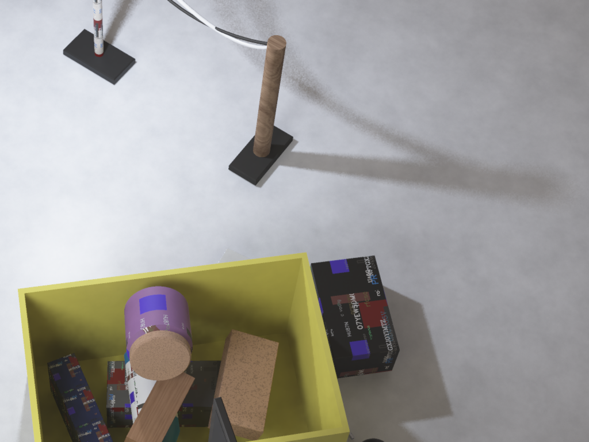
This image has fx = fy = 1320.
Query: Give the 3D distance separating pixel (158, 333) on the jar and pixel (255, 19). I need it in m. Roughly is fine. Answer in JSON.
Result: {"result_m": 0.8}
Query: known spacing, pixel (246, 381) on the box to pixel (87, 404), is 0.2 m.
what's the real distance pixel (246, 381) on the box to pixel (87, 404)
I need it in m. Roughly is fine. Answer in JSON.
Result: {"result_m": 0.2}
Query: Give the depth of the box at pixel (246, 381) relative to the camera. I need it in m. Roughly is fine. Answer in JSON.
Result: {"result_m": 1.7}
